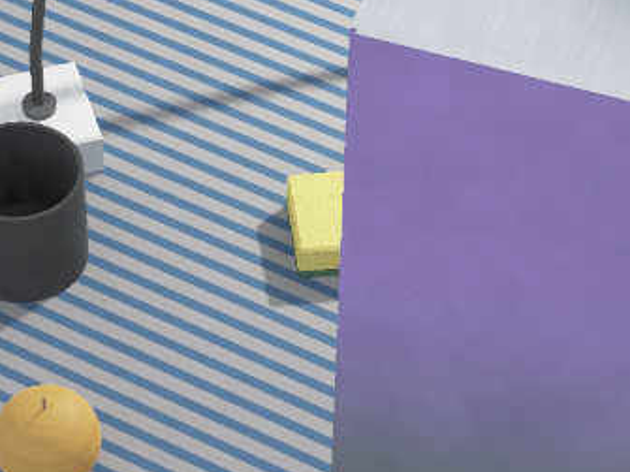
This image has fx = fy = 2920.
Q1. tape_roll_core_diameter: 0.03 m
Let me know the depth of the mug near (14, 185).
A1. 1.84 m

